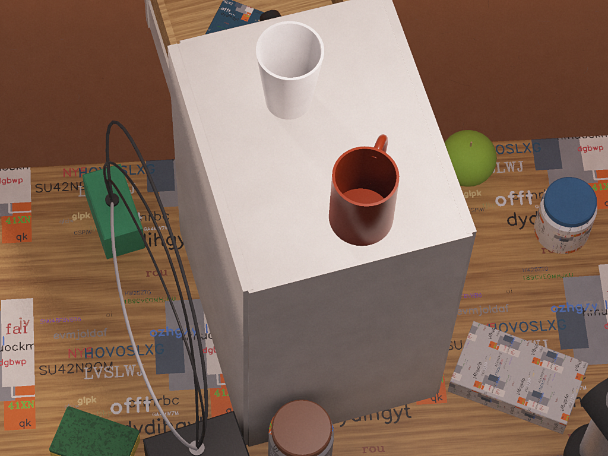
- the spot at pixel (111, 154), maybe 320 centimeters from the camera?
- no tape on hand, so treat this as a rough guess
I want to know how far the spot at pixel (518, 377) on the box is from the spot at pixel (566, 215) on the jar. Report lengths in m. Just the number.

0.22

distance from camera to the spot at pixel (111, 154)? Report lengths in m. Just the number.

3.21

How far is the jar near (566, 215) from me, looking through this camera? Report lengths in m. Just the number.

2.69

